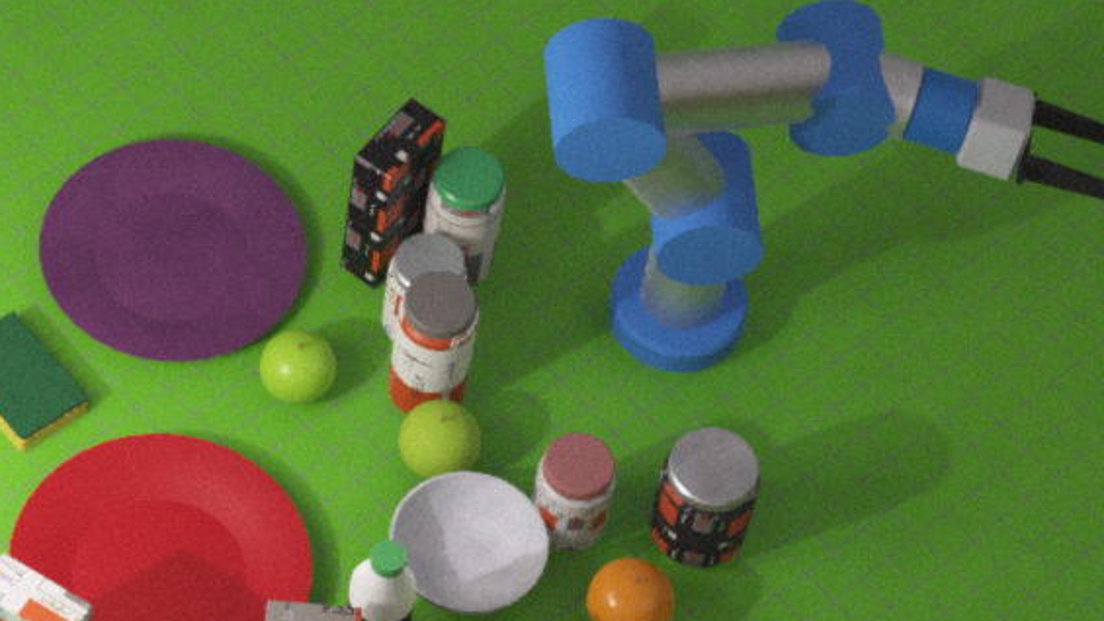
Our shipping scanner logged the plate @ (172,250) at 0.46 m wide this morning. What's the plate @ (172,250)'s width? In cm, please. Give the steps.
True size ~ 46.0 cm (from the question)
There's nothing to calculate: the width is 46.0 cm.
